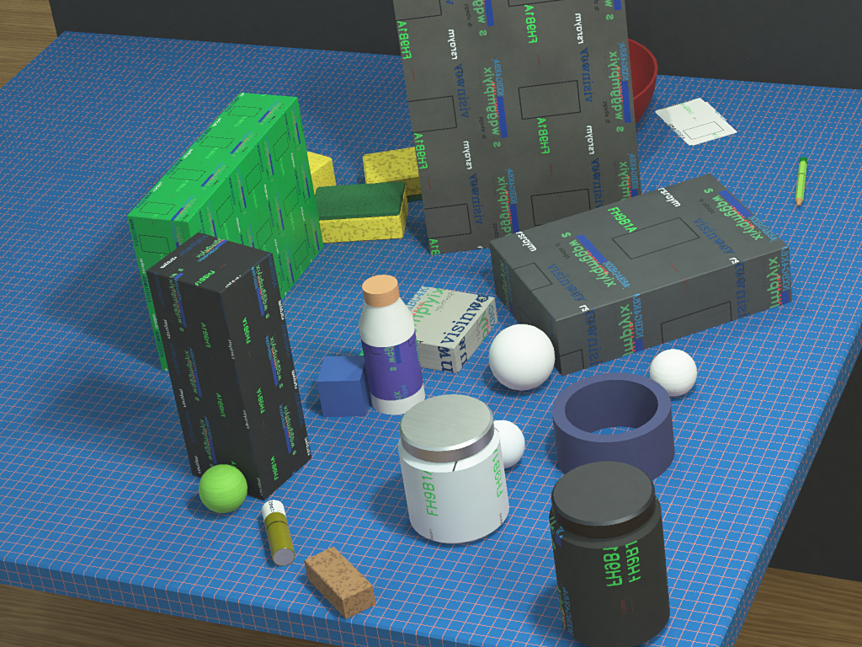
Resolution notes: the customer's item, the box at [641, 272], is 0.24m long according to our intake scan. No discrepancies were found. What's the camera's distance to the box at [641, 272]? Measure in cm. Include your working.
Physical size = 24.0 cm (your figure)
Opposite edges: (511, 312), (772, 232)
Size in pixels = sqrt((772 - 511)^2 + (312 - 232)^2) = 273 px
Focal length: about 2290 px
Depth = focal length * physical size / size in pixels = 2290 * 24.0 / 273 = 201.3 cm
